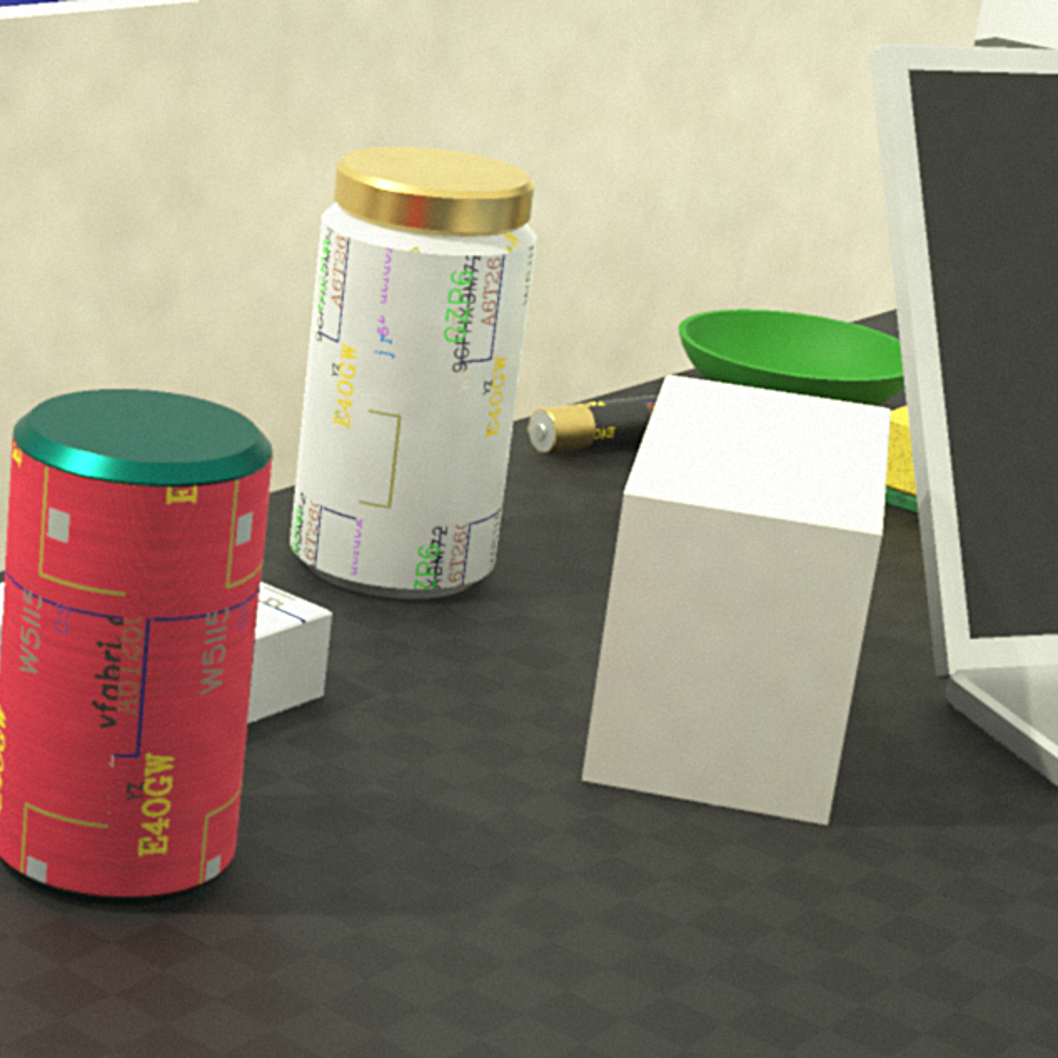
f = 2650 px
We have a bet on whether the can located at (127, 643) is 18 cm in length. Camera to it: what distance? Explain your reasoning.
Physical size ≈ 13.2 cm
Edge pixels: (107, 902), (146, 392)
Size in the image = sqrt((146 - 107)^2 + (902 - 392)^2) = 511 px
Distance = focal length * physical size / size in the image = 2650 * 13.2 / 511 = 68.5 cm
